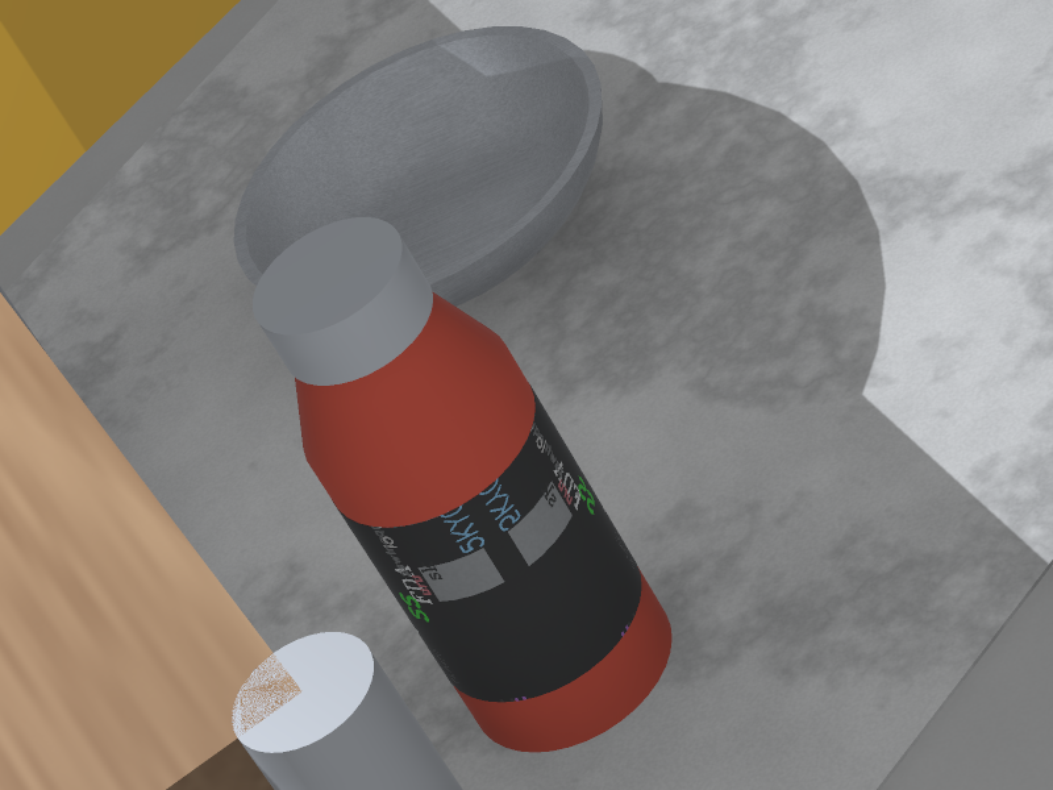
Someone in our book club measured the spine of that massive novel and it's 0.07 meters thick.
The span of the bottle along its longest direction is 0.114 meters.
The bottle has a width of 0.042 meters.
